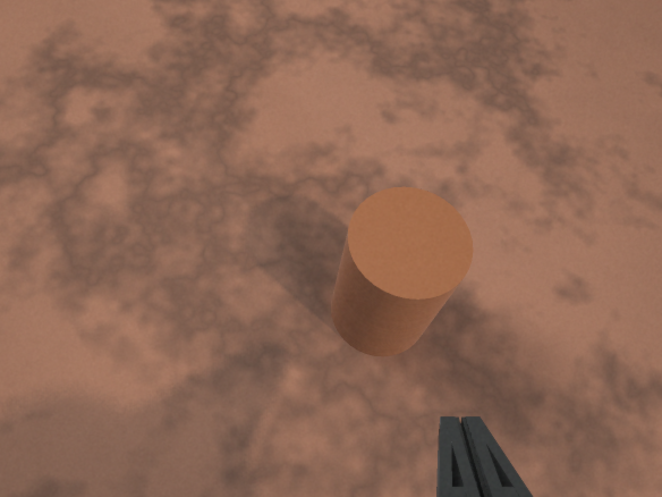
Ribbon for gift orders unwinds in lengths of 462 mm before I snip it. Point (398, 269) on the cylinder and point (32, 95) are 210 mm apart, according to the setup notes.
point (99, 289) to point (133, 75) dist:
119 mm
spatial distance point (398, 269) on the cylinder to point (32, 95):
210 mm
